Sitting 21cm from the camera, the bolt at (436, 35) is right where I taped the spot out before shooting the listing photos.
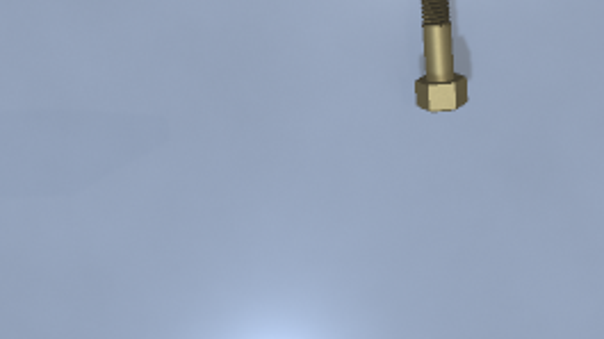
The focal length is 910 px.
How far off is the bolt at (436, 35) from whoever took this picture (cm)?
21cm.

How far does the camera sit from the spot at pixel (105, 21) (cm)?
Approximately 23cm.

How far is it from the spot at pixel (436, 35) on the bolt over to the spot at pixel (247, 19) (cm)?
Approximately 5cm.

